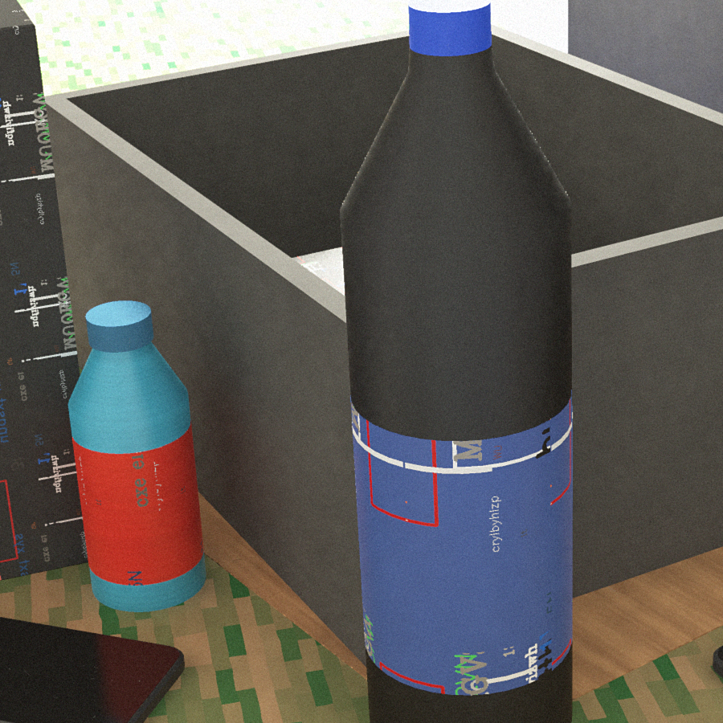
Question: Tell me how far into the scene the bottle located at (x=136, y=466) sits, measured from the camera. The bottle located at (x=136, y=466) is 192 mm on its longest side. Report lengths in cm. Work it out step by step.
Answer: Real span = 19.2 cm (as stated)
Endpoints: (117, 301), (151, 611)
Apparent span = √((151 - 117)² + (611 - 301)²) = 312 px
Focal length ≈ 1820 px
Depth = focal length × real span / apparent span = 1820 × 19.2 / 312 = 112.0 cm
